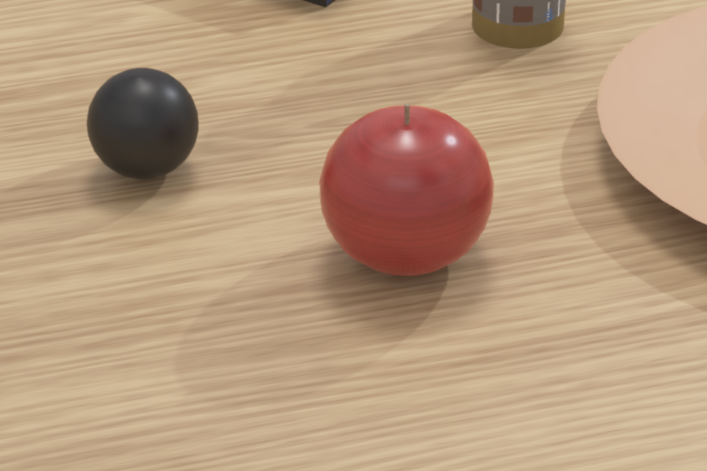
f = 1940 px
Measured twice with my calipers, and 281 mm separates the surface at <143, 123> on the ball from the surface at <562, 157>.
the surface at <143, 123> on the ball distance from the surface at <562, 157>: 281 mm
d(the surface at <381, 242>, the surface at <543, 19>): 323 mm
